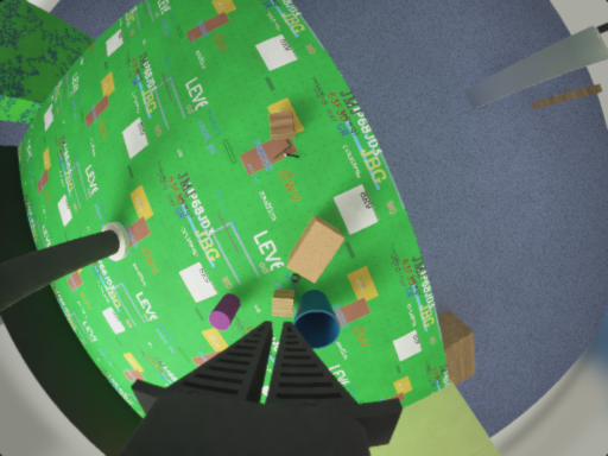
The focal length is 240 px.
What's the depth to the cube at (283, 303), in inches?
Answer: 16.3in
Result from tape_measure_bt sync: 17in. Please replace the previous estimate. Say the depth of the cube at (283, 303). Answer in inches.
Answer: 17in
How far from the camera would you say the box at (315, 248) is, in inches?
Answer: 14.3in
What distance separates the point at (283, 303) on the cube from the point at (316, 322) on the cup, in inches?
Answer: 3.1in
